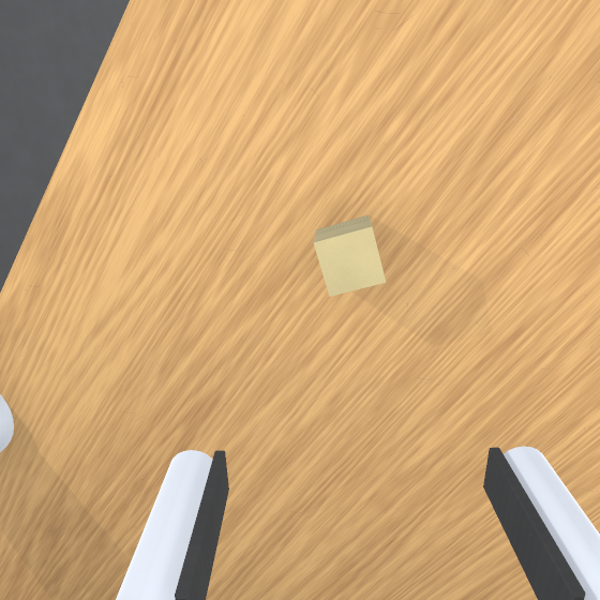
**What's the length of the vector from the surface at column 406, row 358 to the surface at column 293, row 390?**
about 8.8 cm

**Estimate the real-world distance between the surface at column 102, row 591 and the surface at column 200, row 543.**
about 47.2 cm

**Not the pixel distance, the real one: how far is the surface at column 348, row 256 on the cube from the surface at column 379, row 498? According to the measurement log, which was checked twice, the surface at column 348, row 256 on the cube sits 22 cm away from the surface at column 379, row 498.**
22 cm

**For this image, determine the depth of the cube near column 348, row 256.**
about 26.3 cm

